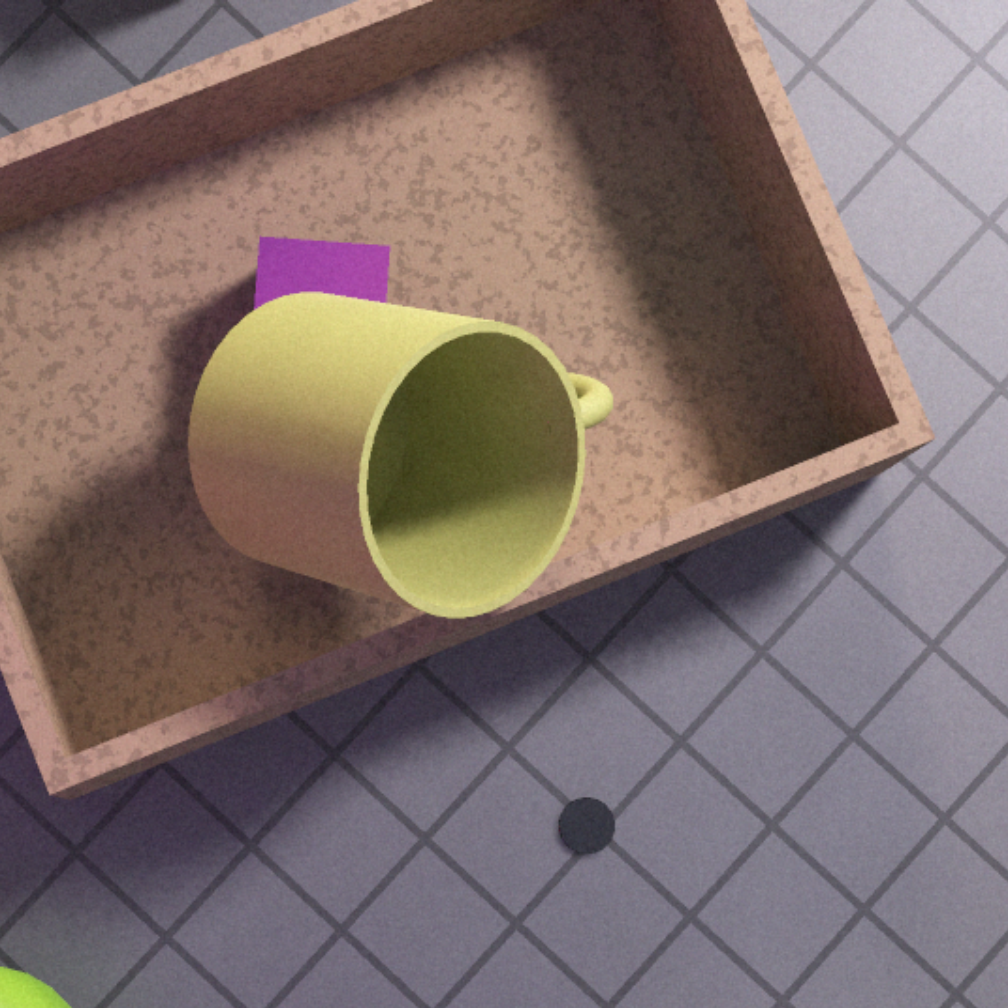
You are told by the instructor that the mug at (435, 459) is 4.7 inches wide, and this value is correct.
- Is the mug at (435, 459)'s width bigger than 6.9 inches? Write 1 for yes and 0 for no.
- 0
